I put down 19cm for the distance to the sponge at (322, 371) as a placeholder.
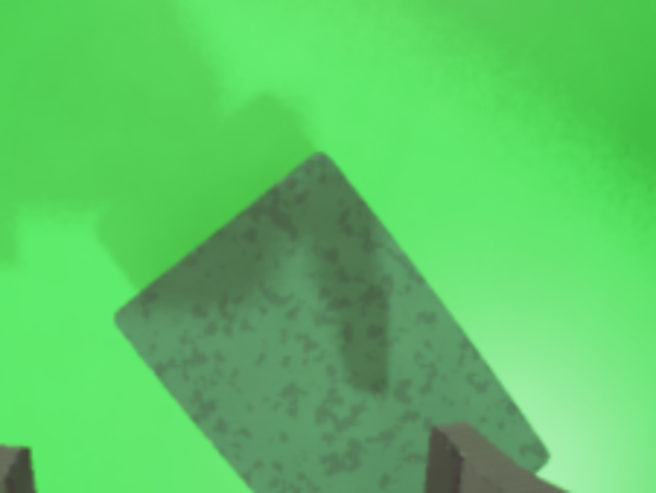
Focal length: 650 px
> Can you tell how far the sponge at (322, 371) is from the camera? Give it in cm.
Maybe 17 centimeters.
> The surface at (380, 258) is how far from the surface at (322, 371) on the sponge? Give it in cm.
~3.4 centimeters
